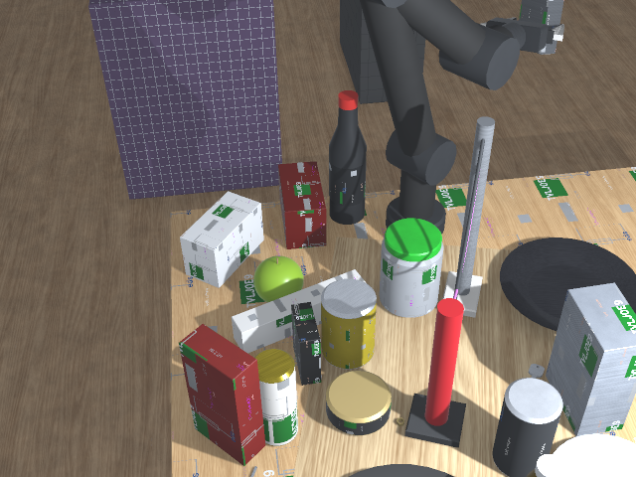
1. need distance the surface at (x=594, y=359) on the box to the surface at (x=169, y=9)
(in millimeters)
1659 mm
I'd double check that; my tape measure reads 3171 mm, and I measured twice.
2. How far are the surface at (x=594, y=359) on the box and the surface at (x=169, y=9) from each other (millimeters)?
3171 mm
